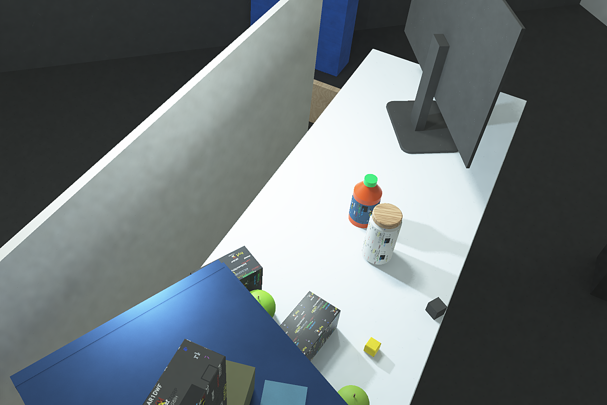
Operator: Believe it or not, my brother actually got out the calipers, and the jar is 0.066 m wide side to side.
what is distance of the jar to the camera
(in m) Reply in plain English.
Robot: The depth is 1.233 m.
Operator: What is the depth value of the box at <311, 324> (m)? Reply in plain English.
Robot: That's 1.126 m.
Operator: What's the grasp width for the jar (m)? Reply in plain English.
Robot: That's given as 0.066 m.
